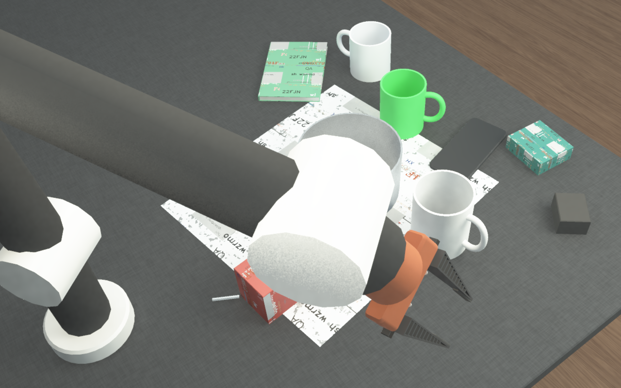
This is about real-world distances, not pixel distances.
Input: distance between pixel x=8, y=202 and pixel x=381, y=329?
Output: 521 millimetres
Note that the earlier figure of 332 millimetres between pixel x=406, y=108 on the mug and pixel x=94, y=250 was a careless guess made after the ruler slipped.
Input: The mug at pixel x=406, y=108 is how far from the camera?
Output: 1152 millimetres
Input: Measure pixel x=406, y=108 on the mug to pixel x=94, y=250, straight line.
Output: 574 millimetres
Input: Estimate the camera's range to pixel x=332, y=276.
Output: 505 millimetres
